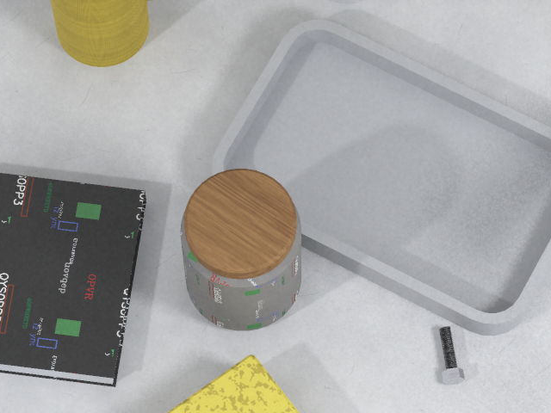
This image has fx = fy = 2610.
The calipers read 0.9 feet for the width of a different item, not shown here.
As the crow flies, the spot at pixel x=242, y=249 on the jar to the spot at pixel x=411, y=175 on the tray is 0.6 feet.
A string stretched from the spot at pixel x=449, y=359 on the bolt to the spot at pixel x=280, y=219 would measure 0.5 feet.
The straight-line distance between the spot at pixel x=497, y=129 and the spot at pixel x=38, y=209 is 1 foot.
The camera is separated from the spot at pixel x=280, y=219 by 5.4 feet.
